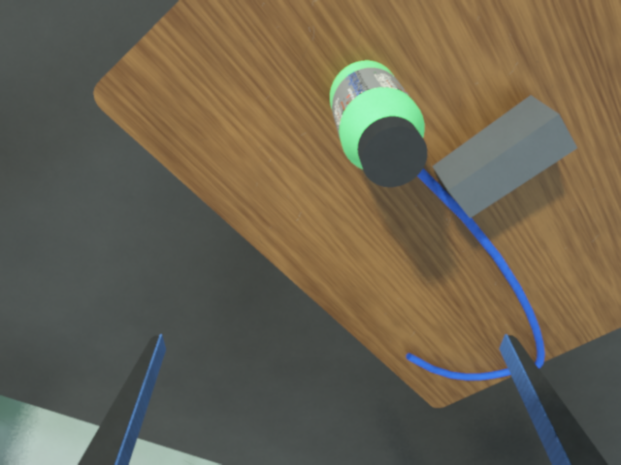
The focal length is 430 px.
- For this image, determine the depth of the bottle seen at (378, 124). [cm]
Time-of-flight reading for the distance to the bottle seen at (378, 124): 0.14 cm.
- I think there's been a mix-up: it looks like 19.3 cm, not 0.14 cm.
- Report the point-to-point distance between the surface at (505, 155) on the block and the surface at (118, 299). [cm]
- 30.5 cm
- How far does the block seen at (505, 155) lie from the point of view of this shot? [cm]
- 25.8 cm
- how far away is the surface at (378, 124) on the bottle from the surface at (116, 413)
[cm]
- 14.9 cm
